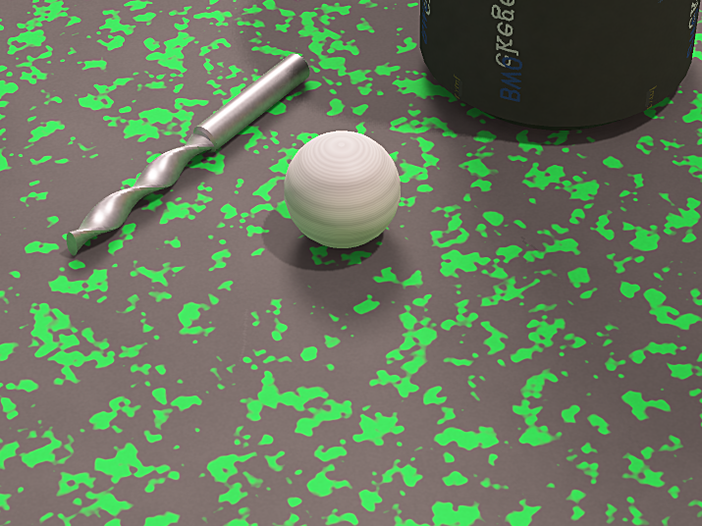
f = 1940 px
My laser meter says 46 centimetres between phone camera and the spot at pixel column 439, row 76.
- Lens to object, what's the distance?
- 46 centimetres
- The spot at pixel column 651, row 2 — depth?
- about 43.1 centimetres
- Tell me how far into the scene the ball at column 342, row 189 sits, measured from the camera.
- about 41.1 centimetres
